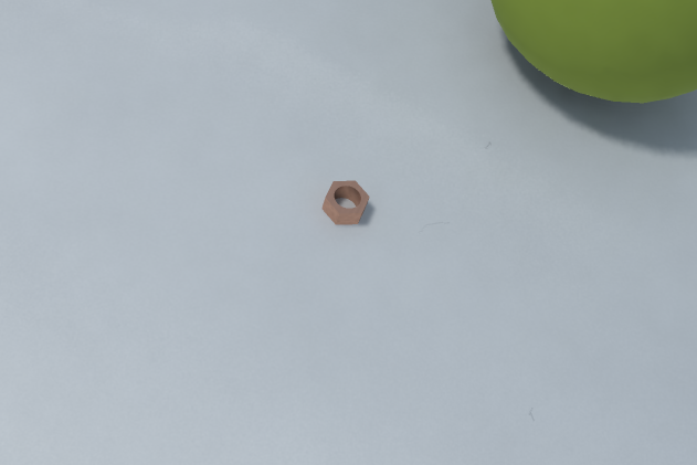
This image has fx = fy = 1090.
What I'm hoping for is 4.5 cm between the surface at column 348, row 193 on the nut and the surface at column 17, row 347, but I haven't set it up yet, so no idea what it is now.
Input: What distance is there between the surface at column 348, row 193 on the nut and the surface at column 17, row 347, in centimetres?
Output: 8.7 cm
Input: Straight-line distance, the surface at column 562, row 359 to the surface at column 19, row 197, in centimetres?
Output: 13.2 cm
